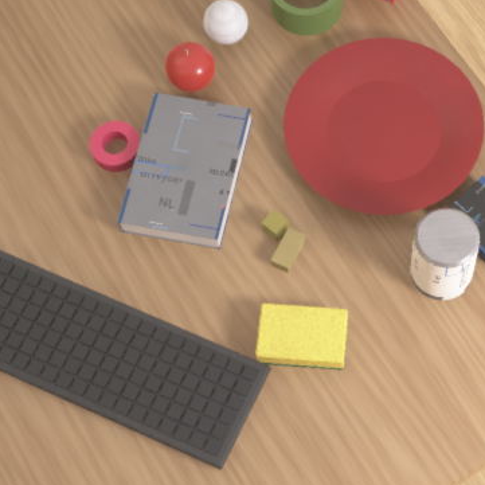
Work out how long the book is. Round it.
~0.2 meters
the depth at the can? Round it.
~1.5 meters
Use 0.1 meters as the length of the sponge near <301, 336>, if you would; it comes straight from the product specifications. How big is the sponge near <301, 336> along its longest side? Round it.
0.1 meters
